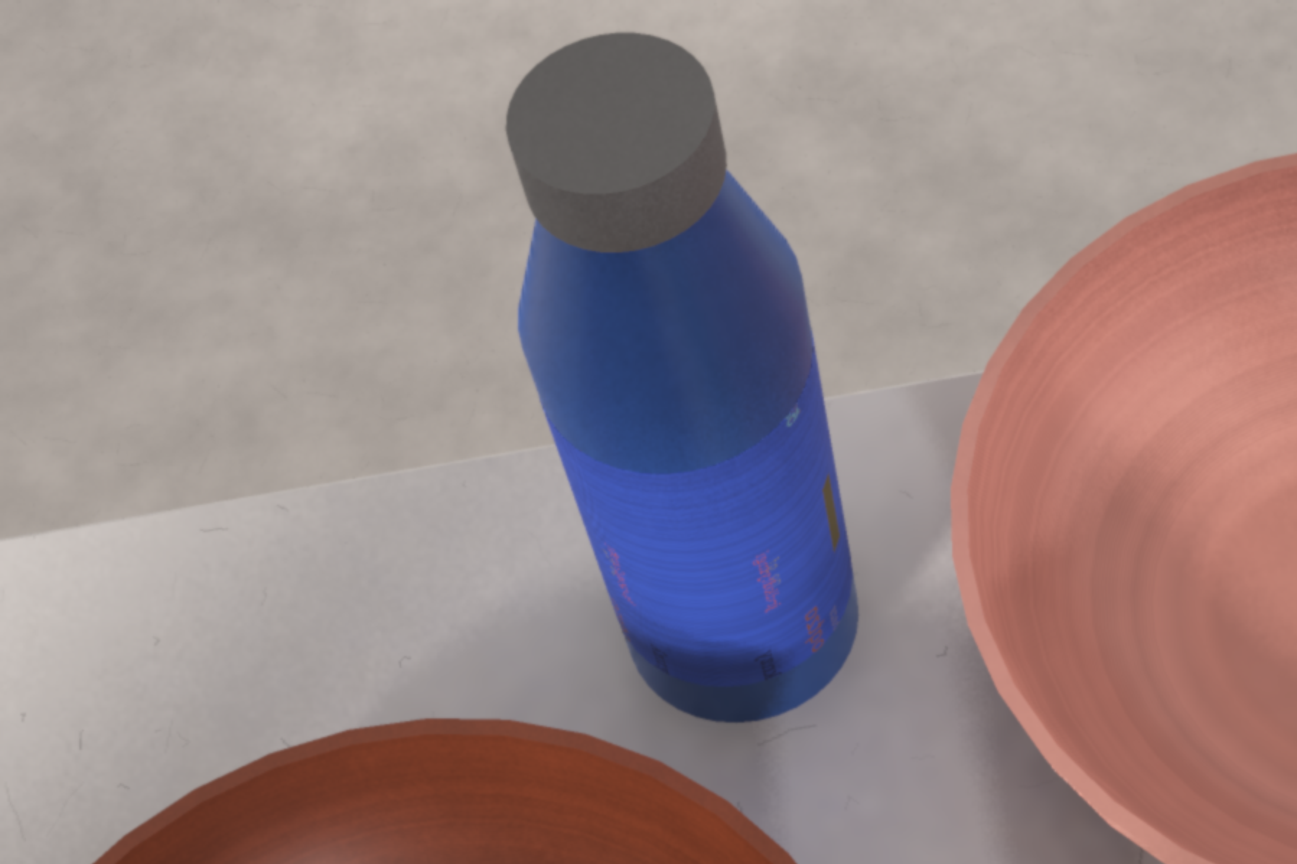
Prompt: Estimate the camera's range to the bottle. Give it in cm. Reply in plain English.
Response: 35.2 cm or so.

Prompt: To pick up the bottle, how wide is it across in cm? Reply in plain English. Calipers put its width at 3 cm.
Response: You said it's 3 cm.

